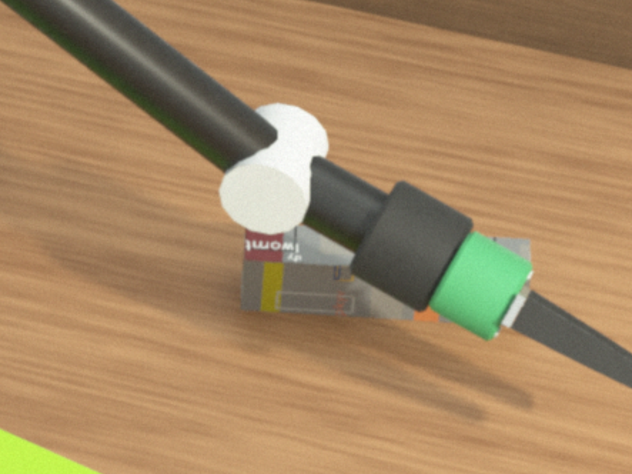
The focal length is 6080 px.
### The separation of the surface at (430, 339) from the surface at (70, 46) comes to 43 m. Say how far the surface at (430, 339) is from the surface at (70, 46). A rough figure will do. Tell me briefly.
43 m can't be right. It looks like about 43cm.

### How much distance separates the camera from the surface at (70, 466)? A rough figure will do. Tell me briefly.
About 387cm from the camera.

